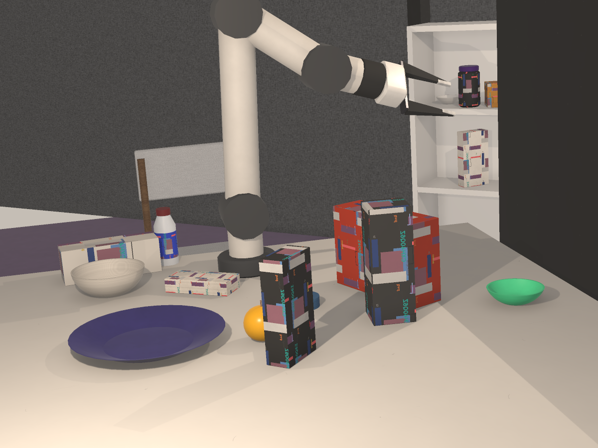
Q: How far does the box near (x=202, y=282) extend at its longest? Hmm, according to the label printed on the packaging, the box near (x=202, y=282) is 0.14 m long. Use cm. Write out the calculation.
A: Real size = 14.0 cm, as given
Answer: 14.0 cm
